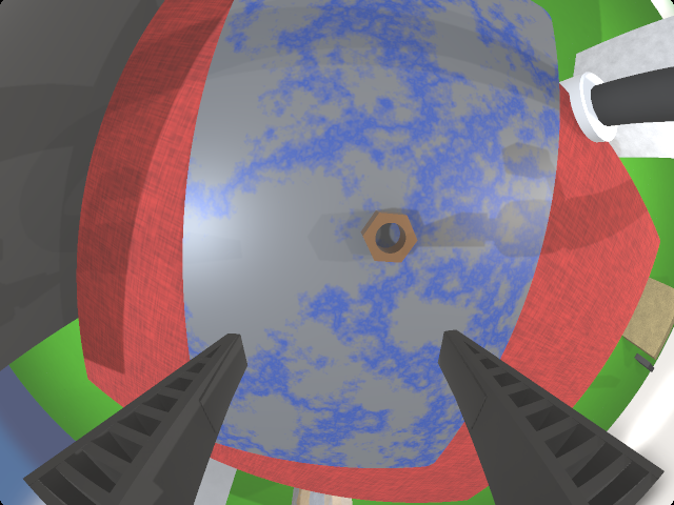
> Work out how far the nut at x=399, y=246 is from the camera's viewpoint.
Roughly 20.9cm.
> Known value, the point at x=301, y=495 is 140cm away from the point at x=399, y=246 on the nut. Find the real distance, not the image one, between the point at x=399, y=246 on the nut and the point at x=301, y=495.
140cm.
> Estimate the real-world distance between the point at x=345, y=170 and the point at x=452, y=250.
Roughly 10.9cm.
